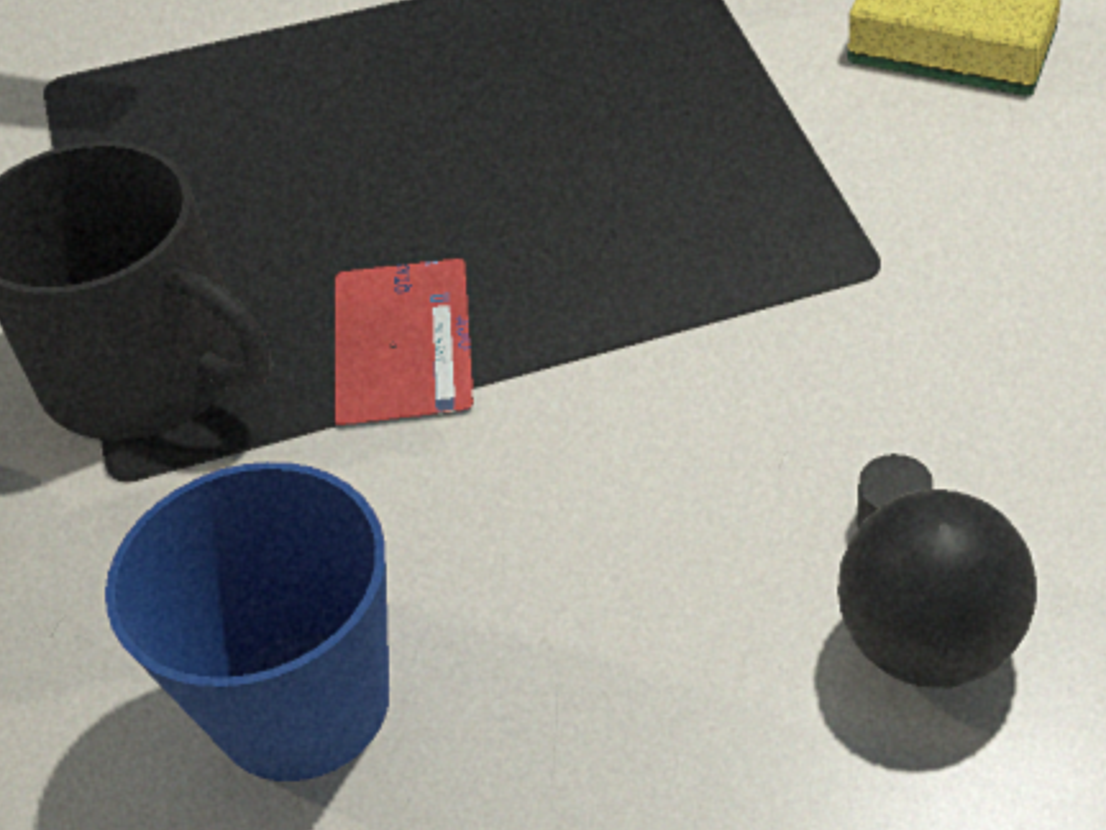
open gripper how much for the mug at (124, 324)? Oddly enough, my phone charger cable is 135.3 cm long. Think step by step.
Depth ≈ 62.4 cm
Edges: (9, 339), (208, 240)
Size in the image = √((208 - 9)² + (339 - 240)²) = 222 px
Focal length ≈ 1680 px
Actual size = depth × size in the image / focal length = 62.4 × 222 / 1680 = 8.2 cm
